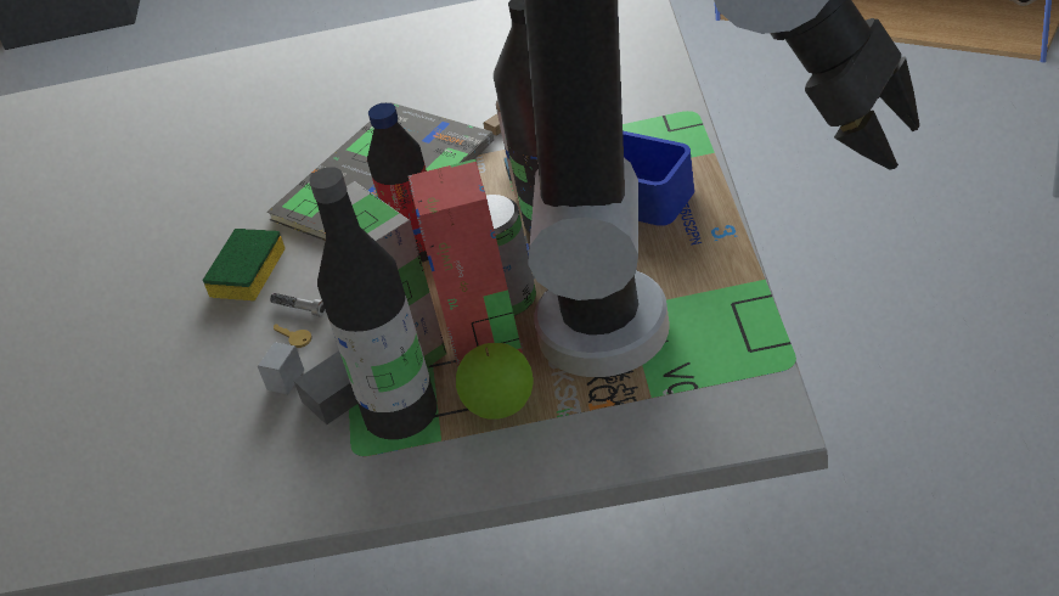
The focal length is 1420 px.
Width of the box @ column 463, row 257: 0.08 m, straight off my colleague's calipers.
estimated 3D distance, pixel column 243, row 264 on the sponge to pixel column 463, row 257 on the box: 0.45 m.
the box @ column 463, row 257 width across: 0.08 m.
